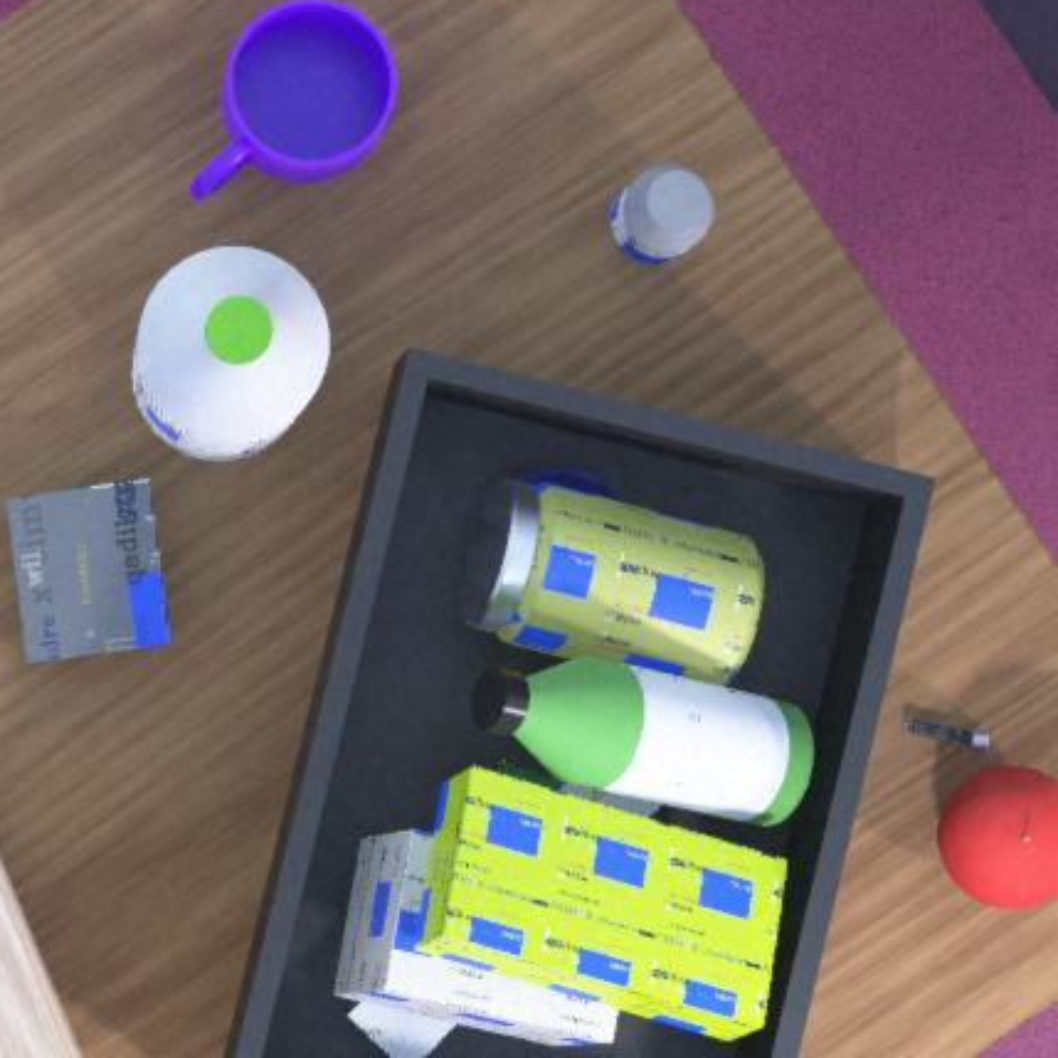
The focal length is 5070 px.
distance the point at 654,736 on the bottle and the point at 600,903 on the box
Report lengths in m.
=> 0.08 m.
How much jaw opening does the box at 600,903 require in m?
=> 0.09 m.
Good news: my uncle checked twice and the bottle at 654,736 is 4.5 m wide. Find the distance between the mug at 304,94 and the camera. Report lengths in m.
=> 2.57 m.
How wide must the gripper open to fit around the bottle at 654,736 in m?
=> Roughly 0.06 m. The 4.5 m figure must have the wrong number or unit.
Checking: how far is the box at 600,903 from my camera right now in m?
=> 2.4 m.
